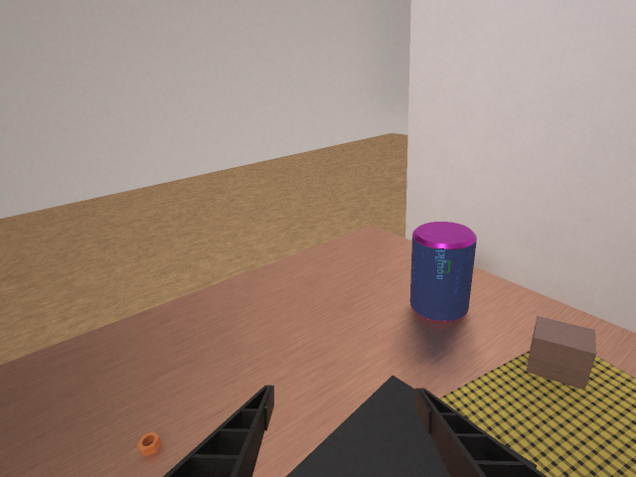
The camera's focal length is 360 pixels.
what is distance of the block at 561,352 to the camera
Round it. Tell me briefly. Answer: Close to 34 cm.
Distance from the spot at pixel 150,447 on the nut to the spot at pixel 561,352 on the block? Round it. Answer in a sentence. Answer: They're about 39 cm apart.
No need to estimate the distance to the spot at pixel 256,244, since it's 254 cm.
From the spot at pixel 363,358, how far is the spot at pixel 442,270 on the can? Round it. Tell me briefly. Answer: Straight line: 14 cm.
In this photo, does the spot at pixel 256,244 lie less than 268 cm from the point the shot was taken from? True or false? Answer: True.
